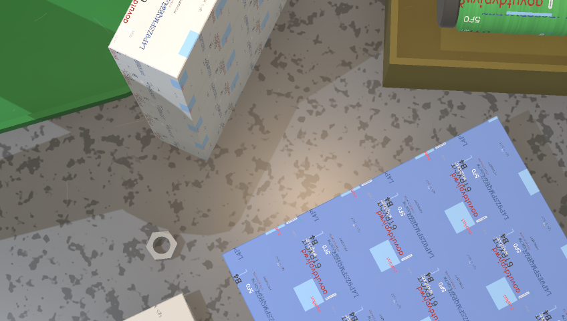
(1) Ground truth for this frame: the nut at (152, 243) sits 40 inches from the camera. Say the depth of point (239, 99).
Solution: 41.8 inches.
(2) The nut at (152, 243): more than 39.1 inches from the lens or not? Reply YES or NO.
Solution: YES.
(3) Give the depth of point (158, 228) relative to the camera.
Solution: 40.7 inches.
